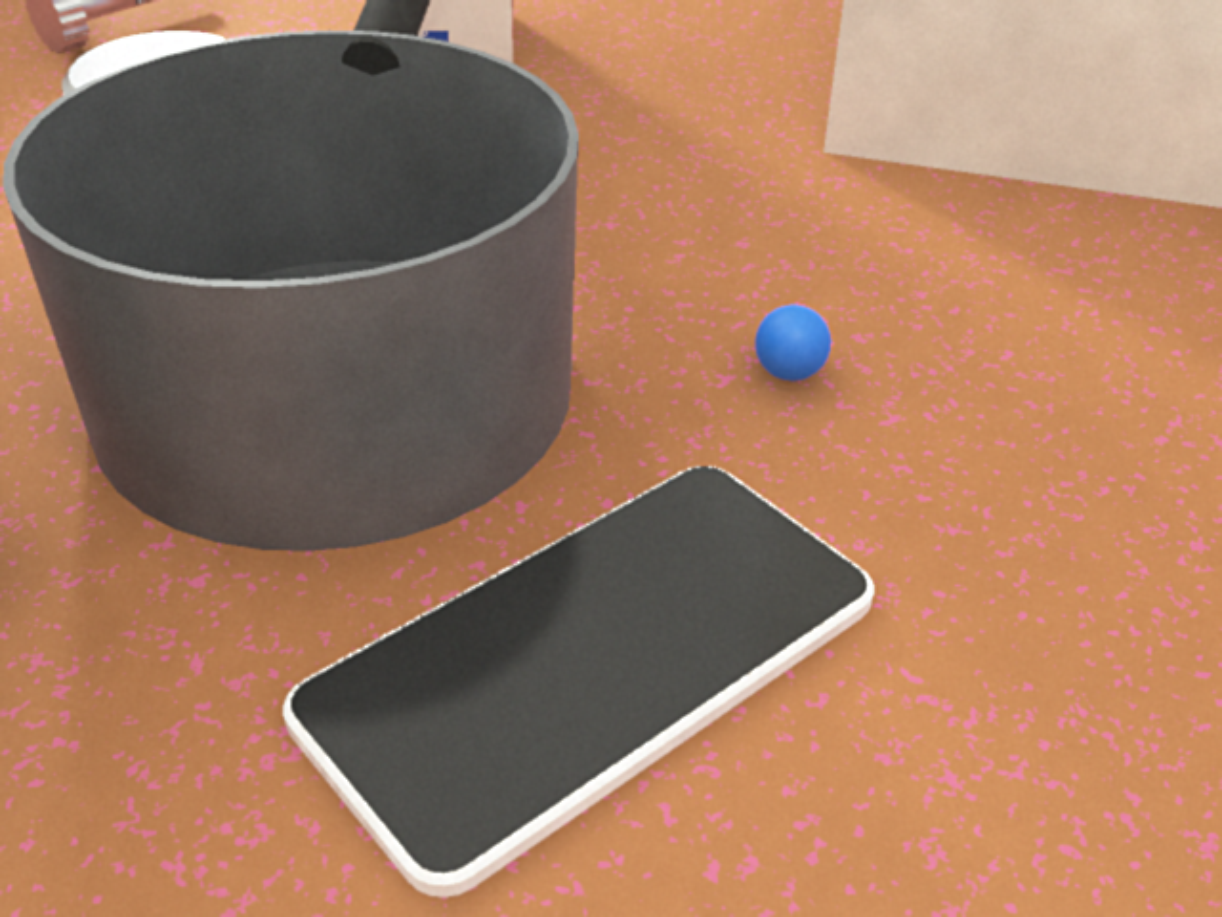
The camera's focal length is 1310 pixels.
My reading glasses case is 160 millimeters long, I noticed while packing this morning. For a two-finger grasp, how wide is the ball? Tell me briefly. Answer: roughly 26 millimeters
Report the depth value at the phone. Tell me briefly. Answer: Roughly 349 millimeters from the viewpoint.
